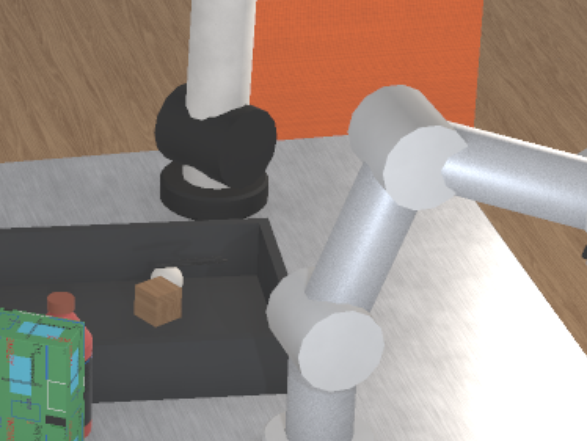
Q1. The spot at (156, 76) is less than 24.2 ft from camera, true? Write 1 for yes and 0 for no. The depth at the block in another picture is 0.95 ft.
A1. 1

